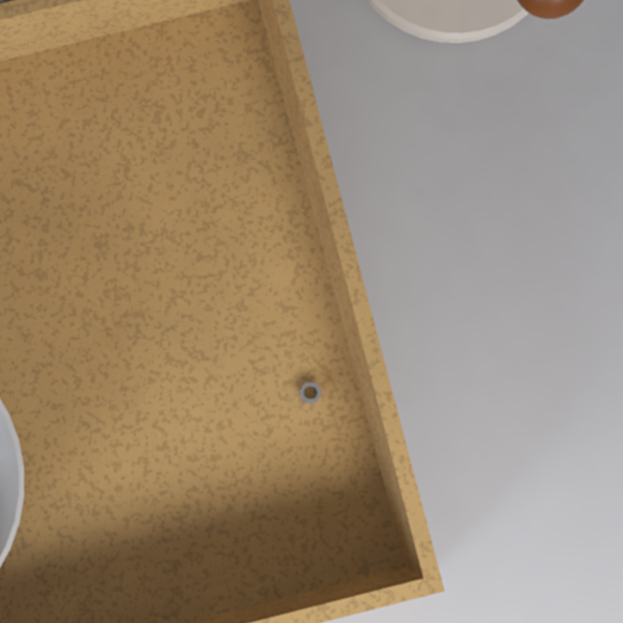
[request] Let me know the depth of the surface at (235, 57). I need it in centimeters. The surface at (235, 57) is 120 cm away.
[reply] 120 cm.
